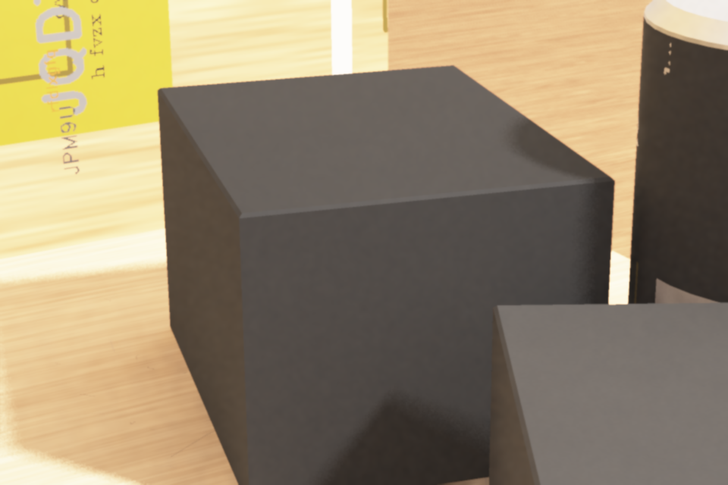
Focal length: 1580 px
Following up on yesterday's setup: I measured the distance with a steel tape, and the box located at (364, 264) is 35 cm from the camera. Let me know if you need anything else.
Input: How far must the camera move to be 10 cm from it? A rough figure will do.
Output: 25 cm
